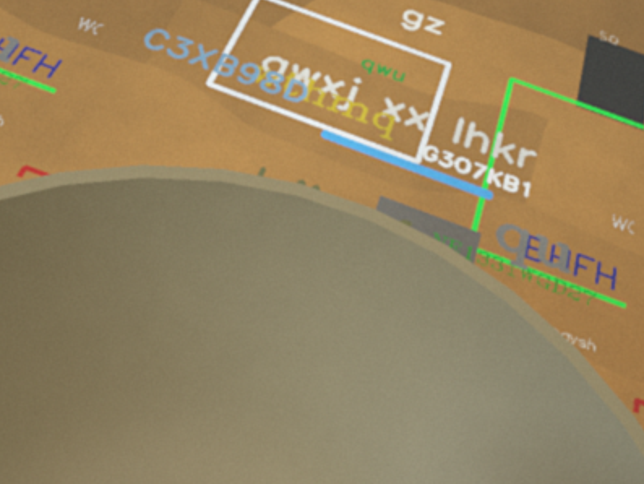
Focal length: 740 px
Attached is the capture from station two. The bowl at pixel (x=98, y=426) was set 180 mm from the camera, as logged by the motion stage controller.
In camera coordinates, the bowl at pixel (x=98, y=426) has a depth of 180 mm.
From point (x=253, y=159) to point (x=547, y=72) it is 128 mm.
